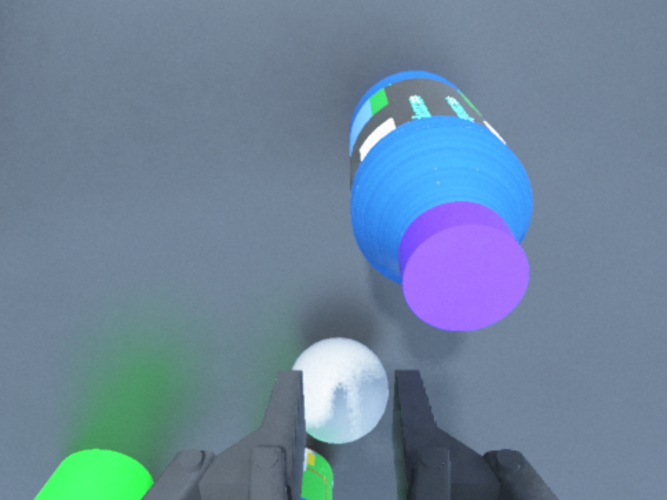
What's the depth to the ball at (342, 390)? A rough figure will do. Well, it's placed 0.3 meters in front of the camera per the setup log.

It's 0.3 meters, as stated.

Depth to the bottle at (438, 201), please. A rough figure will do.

0.16 meters from the camera.

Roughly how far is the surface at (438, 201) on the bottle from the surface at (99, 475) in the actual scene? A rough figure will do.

I get 0.34 meters.

